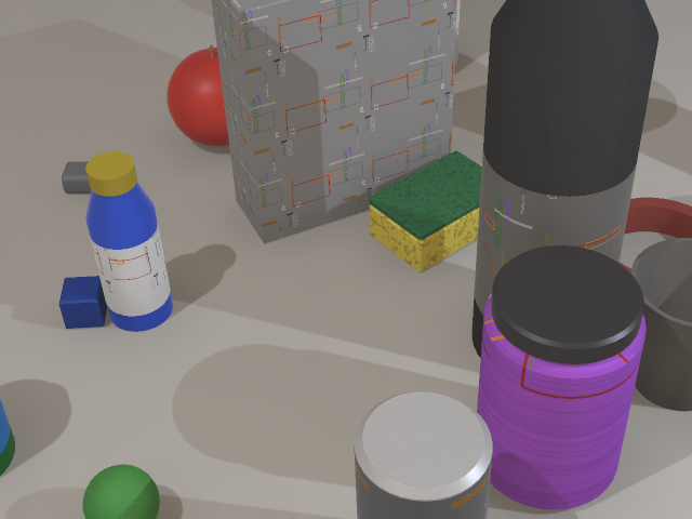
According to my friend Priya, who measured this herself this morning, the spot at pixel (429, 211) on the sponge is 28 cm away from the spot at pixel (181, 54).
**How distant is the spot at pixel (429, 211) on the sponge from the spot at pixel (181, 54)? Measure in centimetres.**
It comes to 28 cm.

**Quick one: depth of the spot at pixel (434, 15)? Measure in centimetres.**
The depth is 59.2 cm.

